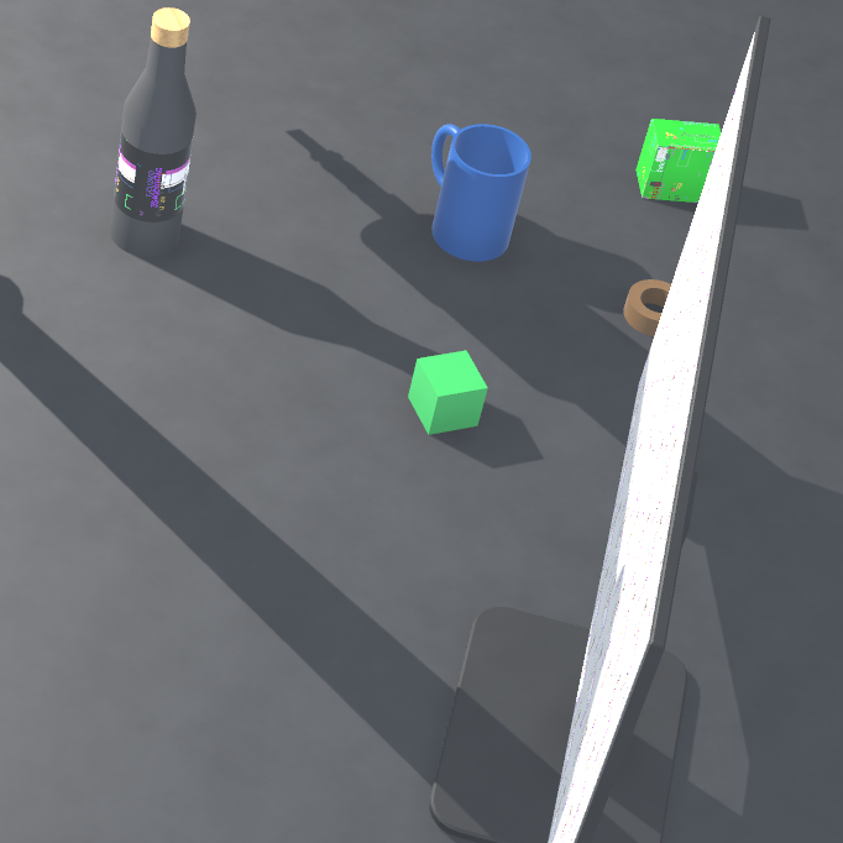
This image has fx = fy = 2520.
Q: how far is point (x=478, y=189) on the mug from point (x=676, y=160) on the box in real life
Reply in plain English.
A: As the crow flies, point (x=676, y=160) on the box to point (x=478, y=189) on the mug is 0.23 m.
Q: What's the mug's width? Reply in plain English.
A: In reality, the mug is 0.07 m wide.
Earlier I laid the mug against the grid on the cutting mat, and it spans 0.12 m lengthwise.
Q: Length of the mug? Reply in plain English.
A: The true length of the mug, not its pixel size, is 0.12 m.
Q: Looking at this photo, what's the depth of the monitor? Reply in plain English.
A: The distance from the camera to the monitor is 1.51 m.
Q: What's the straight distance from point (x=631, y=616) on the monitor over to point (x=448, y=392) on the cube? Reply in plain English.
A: Measured point to point, point (x=631, y=616) on the monitor and point (x=448, y=392) on the cube are 0.58 m apart.
